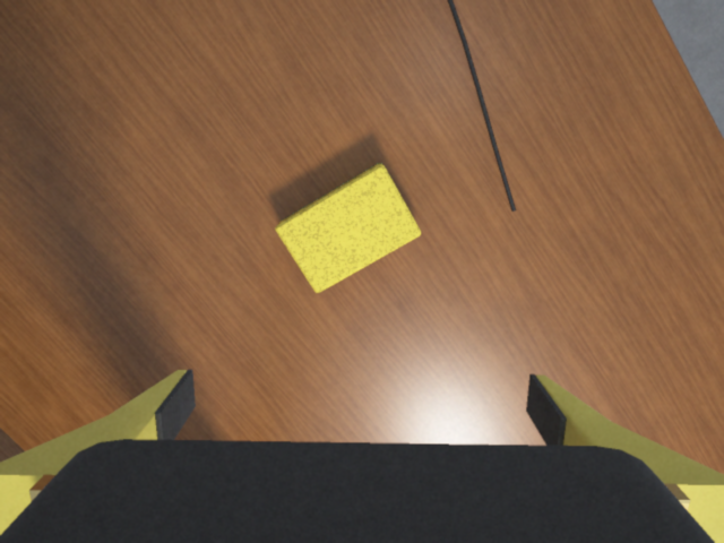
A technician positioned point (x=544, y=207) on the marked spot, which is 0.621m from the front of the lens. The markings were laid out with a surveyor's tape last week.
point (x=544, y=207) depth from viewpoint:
0.621m
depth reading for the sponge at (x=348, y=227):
0.585m
